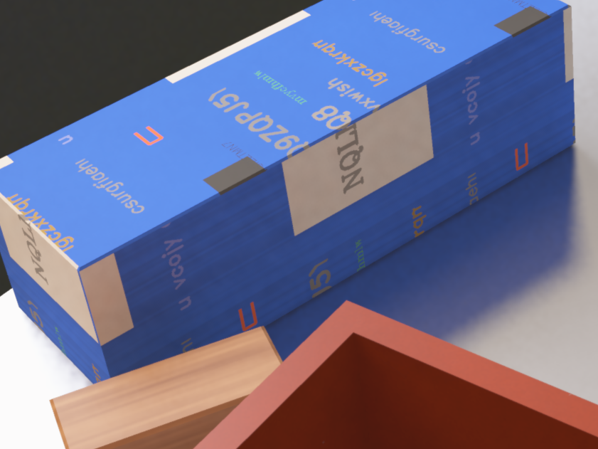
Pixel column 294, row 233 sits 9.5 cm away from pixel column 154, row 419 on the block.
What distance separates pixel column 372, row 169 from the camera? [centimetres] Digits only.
52.5
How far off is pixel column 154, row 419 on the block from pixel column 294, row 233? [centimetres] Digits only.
9.5
